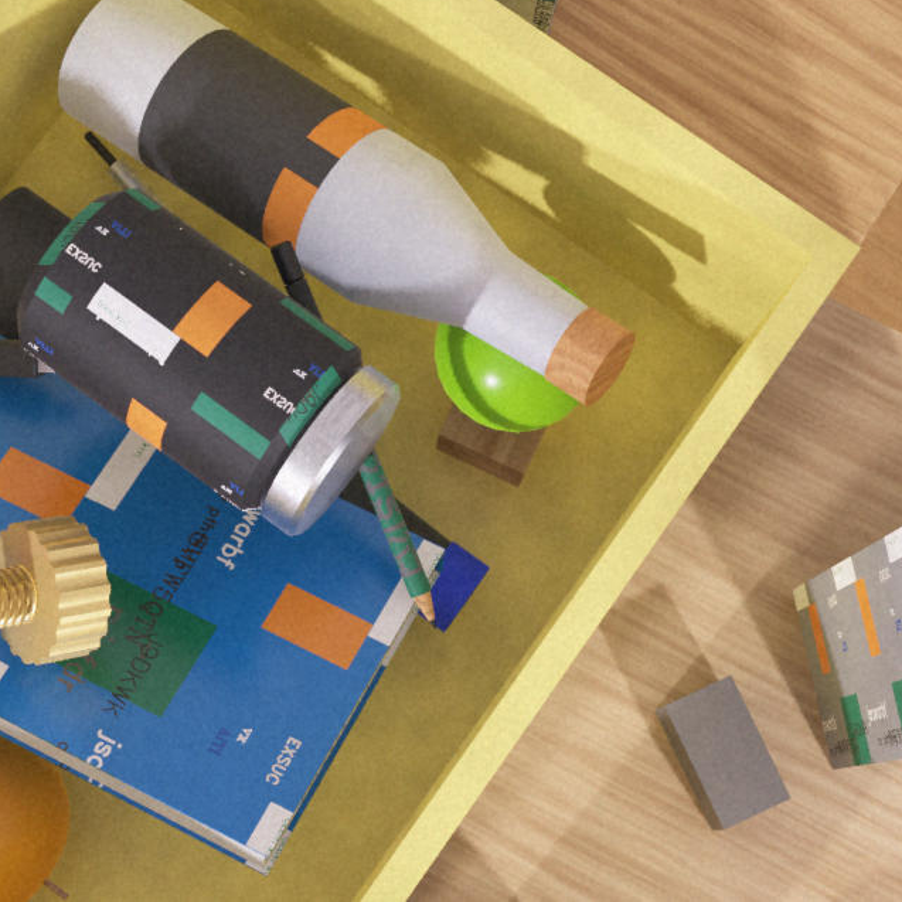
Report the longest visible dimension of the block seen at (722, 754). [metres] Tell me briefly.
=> The true length of the block seen at (722, 754), not its pixel size, is 0.049m.
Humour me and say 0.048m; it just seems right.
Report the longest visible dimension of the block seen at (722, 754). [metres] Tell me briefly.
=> The longest visible dimension of the block seen at (722, 754) is 0.049m.
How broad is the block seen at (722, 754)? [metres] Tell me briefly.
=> The true width of the block seen at (722, 754) is 0.031m.
